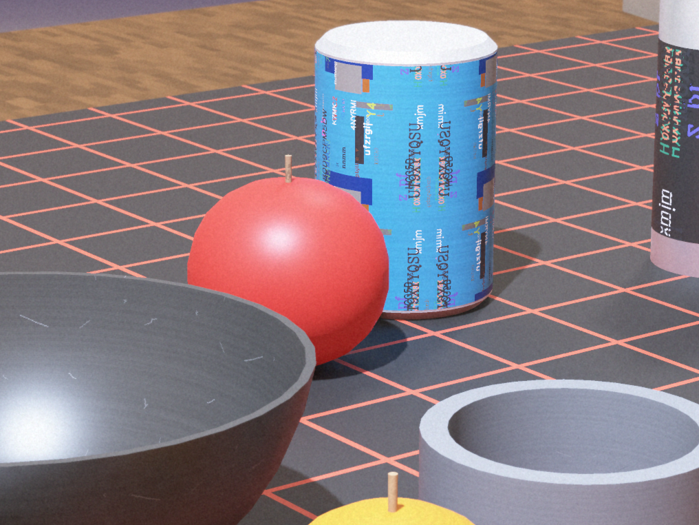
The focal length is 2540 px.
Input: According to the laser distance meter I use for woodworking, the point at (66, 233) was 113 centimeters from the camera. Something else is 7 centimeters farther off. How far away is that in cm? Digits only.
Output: 120
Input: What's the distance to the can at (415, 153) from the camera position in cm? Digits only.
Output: 98.5
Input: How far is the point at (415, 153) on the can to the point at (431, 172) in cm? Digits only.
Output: 1
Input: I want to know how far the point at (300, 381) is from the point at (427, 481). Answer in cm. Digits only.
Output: 5
